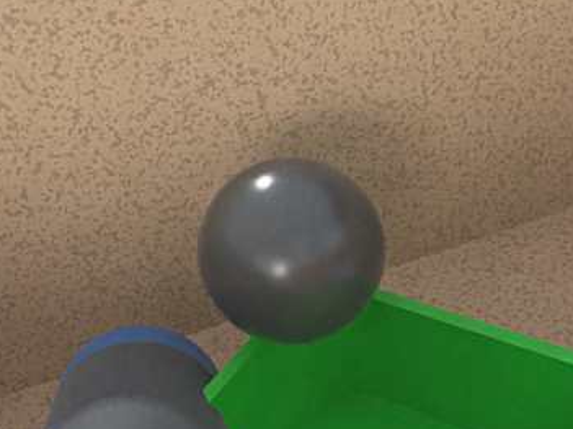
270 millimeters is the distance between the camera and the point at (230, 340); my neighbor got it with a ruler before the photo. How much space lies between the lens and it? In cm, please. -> 27 centimetres.
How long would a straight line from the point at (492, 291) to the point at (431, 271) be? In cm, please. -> ~2.2 centimetres.
